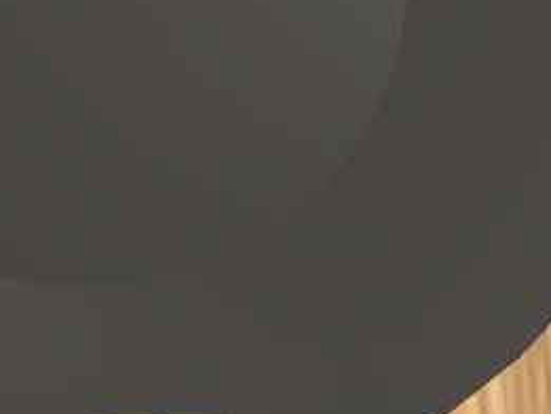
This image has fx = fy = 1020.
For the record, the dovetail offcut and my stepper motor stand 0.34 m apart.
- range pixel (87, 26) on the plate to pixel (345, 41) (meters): 0.05
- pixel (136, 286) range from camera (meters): 0.22
